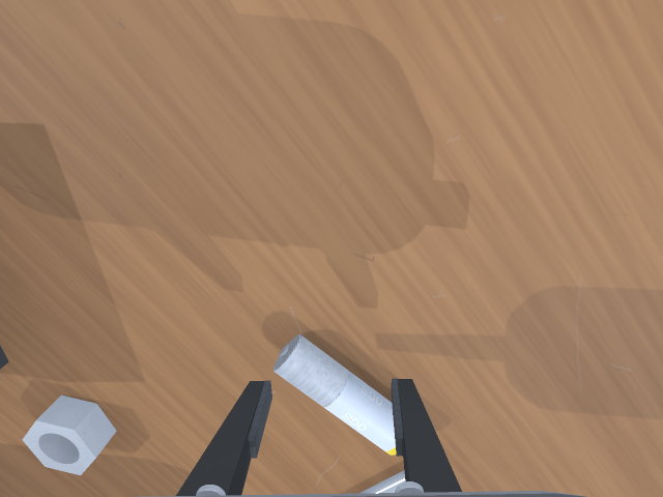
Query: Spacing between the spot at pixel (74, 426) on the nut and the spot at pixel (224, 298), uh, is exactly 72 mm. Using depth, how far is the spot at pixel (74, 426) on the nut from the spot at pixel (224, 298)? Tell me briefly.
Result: 72 mm
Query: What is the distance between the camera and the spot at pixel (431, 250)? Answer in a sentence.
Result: The camera is 123 mm from the spot at pixel (431, 250).
